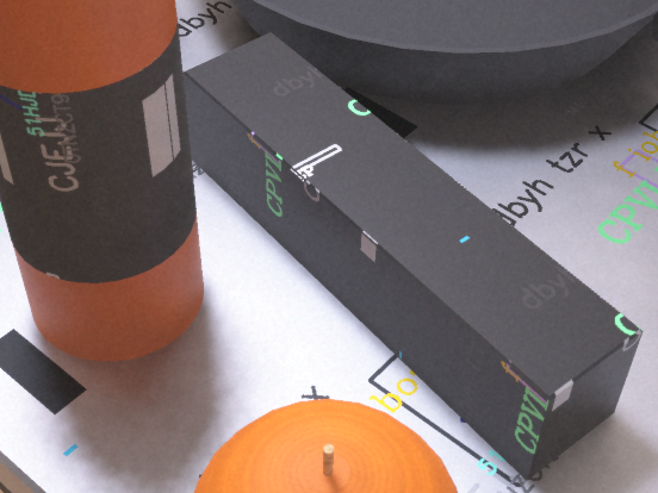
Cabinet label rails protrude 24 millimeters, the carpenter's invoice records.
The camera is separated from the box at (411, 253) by 350 millimeters.
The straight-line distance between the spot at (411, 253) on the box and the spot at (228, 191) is 102 millimeters.
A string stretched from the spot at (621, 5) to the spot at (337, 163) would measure 205 millimeters.
